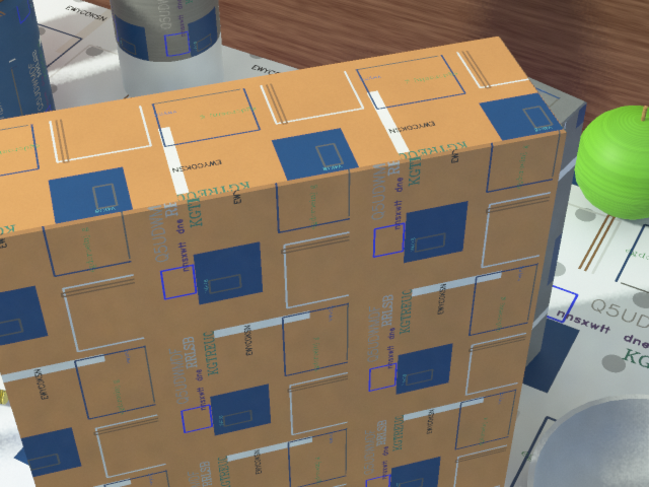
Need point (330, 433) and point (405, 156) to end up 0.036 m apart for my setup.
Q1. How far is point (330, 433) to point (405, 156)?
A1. 0.126 m

